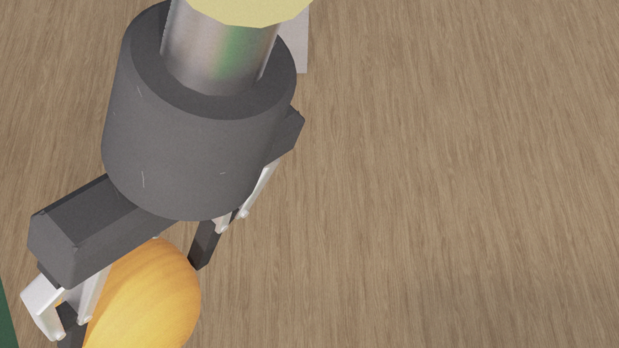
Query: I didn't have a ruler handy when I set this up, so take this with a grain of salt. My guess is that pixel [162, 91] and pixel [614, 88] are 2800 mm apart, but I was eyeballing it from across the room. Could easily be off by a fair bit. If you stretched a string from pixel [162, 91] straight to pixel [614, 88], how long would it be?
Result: About 2312 mm.
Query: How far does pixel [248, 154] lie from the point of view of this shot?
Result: About 404 mm.
